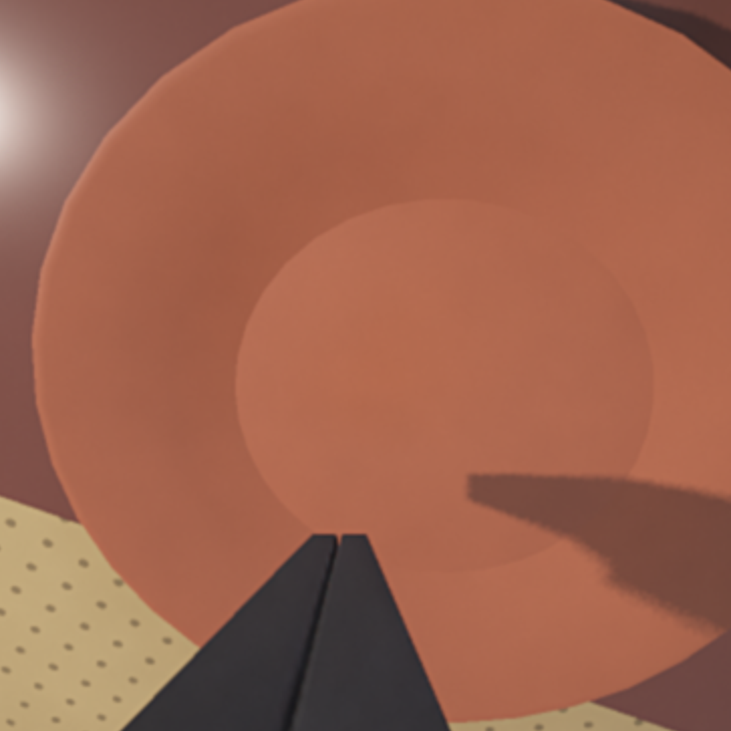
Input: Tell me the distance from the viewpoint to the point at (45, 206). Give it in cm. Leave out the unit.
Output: 17
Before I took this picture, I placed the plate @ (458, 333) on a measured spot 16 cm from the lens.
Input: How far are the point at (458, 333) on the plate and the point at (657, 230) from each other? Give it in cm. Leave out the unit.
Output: 5.8
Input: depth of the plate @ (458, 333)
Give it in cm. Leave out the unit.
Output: 16
